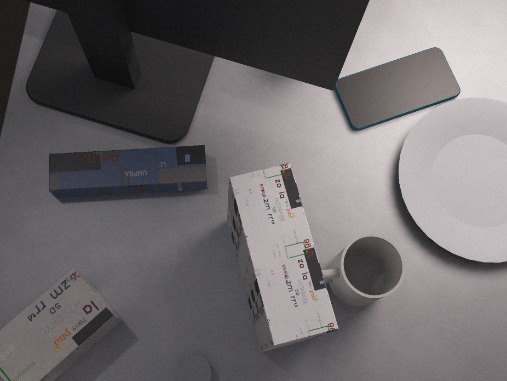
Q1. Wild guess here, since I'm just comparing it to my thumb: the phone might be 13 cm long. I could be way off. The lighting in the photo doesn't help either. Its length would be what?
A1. 15.3 cm

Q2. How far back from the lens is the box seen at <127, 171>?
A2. 84.3 cm

